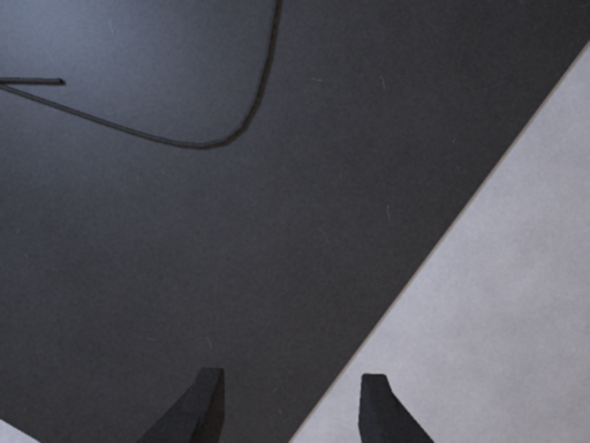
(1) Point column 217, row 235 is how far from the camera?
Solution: 0.277 metres
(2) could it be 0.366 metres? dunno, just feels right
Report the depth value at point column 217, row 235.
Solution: 0.277 metres
